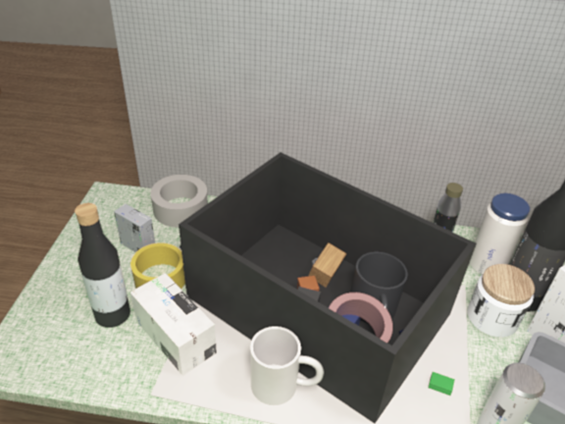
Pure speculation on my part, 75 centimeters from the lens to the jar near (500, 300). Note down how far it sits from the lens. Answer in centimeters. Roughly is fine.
87 centimeters
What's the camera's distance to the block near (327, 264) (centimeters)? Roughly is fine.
97 centimeters
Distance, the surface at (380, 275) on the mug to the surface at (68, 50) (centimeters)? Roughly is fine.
332 centimeters
